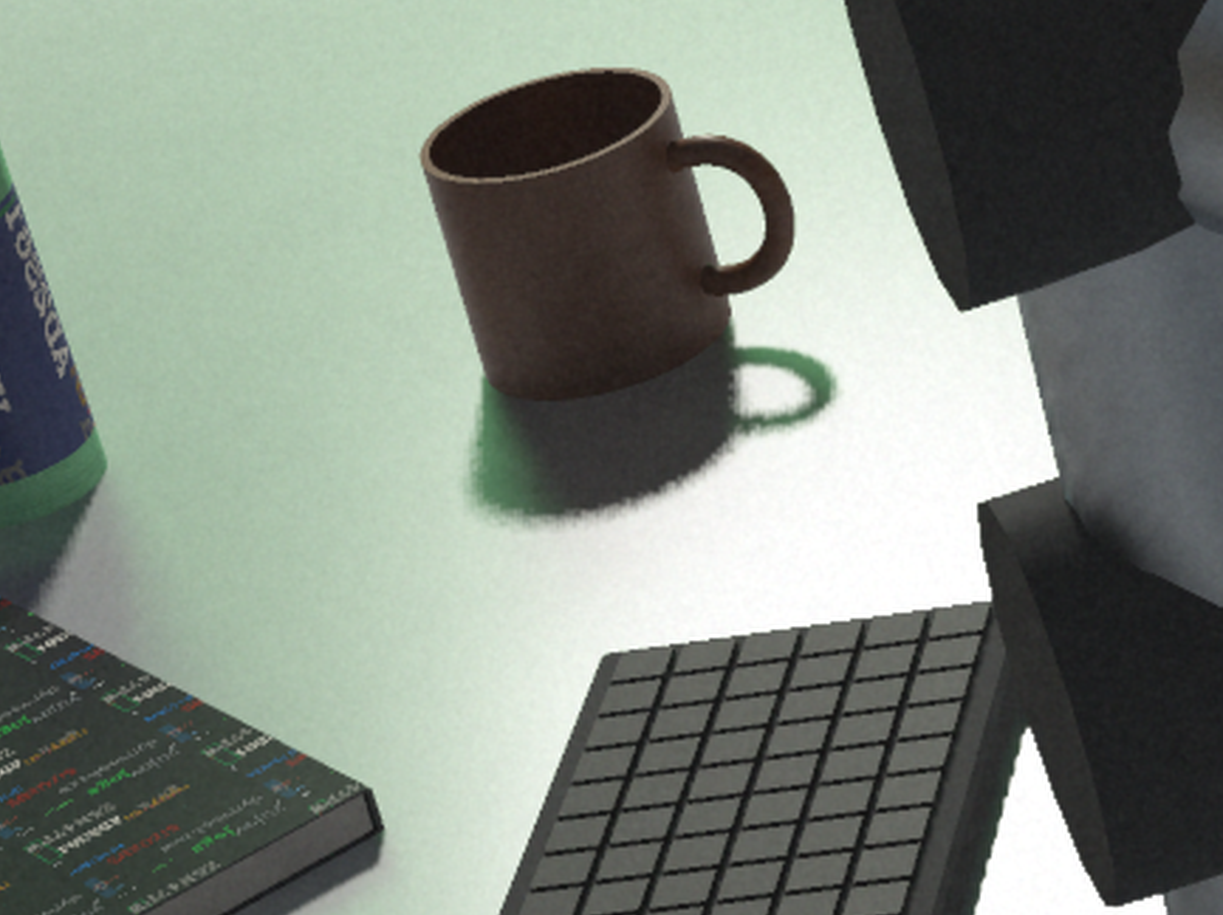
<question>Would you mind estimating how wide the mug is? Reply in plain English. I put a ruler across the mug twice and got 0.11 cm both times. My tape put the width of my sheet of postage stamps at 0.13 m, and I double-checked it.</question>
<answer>I think there's been a mix-up: it looks like 0.11 m, not 0.11 cm.</answer>
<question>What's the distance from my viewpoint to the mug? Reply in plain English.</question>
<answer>It's 1.92 m away.</answer>
